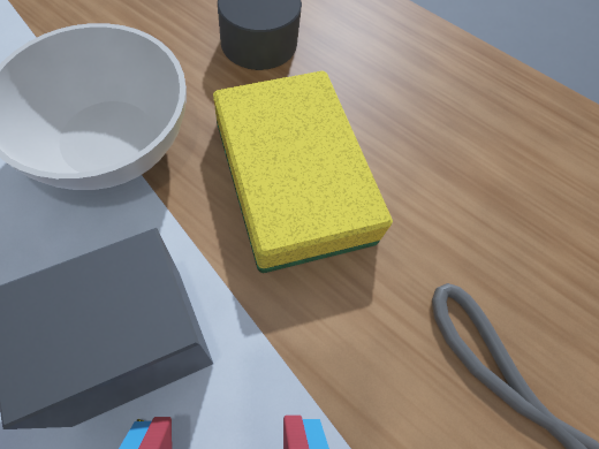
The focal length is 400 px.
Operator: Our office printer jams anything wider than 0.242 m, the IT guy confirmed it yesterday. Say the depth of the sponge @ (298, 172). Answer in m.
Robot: approx. 0.207 m
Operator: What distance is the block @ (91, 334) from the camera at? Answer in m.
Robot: approx. 0.133 m
